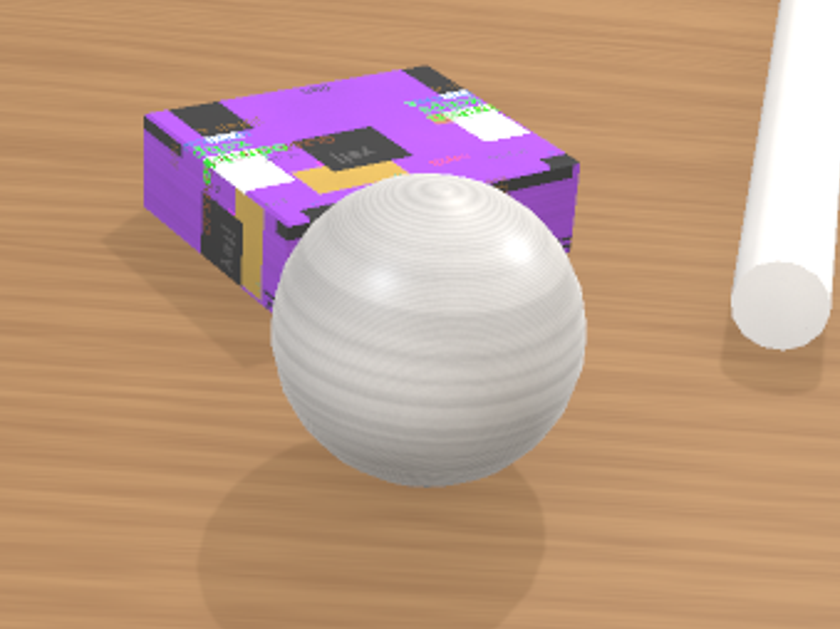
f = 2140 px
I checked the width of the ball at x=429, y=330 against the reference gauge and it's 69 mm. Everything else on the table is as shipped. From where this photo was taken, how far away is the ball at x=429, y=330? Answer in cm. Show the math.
Real size: about 6.9 cm (as stated)
Endpoints: (318, 219), (539, 439)
Apparent size = sqrt((539 - 318)^2 + (439 - 219)^2) = 312 px
Depth = focal length * real size / apparent size = 2140 * 6.9 / 312 = 47.3 cm
